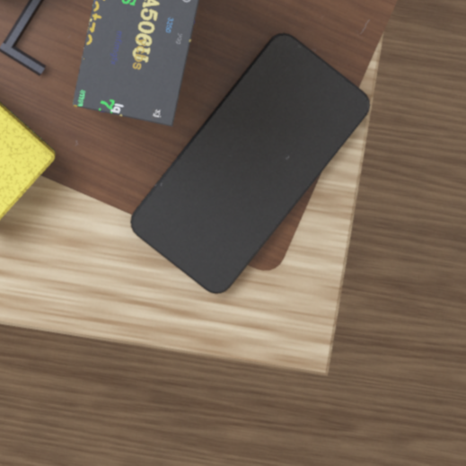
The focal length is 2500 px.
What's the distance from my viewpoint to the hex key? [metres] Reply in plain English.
Measured from the camera, the hex key is 1.56 m away.

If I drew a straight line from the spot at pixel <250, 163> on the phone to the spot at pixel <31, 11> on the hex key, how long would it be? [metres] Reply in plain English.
As the crow flies, the spot at pixel <250, 163> on the phone to the spot at pixel <31, 11> on the hex key is 0.17 m.

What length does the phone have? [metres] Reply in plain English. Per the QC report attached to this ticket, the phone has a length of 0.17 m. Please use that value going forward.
Along its longest axis, the phone measures 0.17 m.

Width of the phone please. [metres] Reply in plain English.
Edge to edge, the phone spans 0.08 m.

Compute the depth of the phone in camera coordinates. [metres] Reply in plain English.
The distance from the camera to the phone is 1.68 m.

